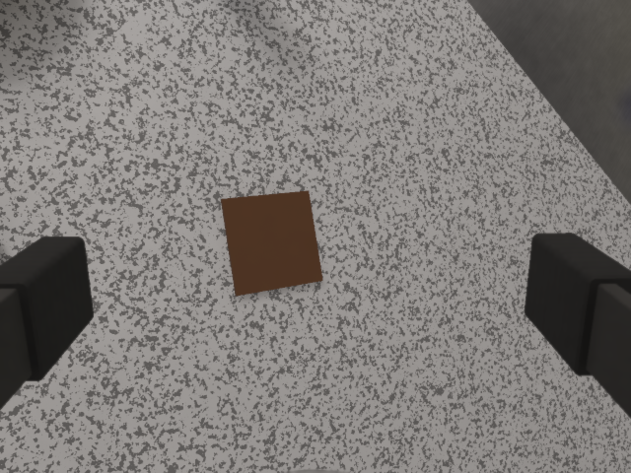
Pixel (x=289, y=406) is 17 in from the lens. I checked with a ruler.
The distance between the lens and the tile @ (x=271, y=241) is 17.2 in.
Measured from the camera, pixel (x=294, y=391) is 17.1 in away.
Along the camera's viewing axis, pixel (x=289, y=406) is 17 in out.
